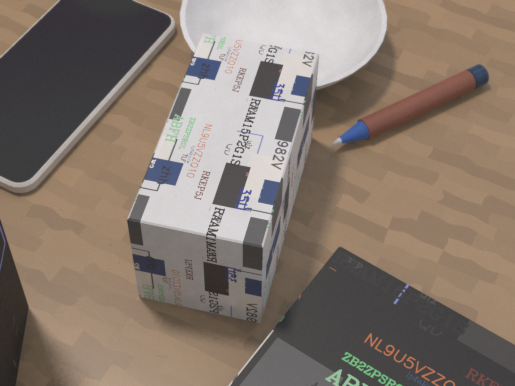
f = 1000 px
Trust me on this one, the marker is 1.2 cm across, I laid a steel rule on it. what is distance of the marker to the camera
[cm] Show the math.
Actual size ≈ 1.2 cm (your figure)
Edges: (405, 98), (414, 117)
Apparent size = √((414 - 405)² + (117 - 98)²) = 21 px
Distance from the camera = focal length × actual size / apparent size = 1000 × 1.2 / 21 = 57.1 cm
